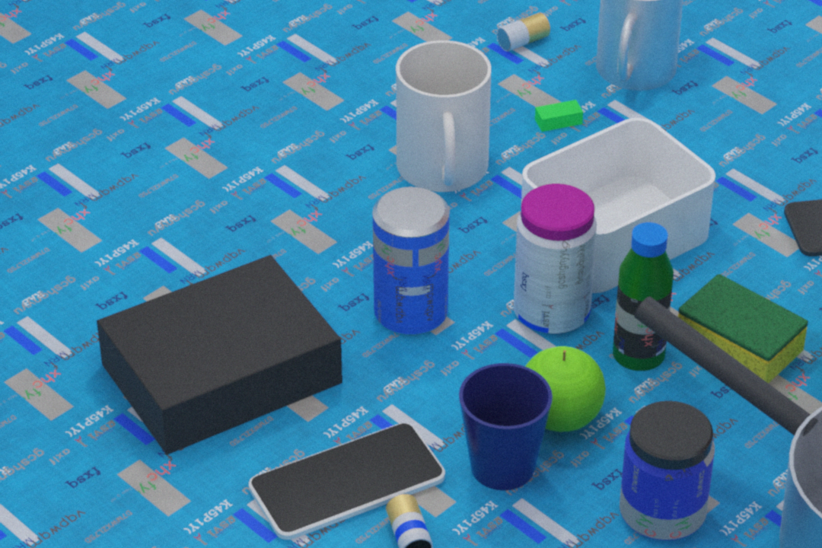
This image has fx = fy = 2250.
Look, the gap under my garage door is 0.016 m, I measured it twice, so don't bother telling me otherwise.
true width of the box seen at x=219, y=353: 0.2 m
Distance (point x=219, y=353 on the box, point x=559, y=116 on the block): 0.5 m
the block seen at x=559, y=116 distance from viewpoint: 2.2 m
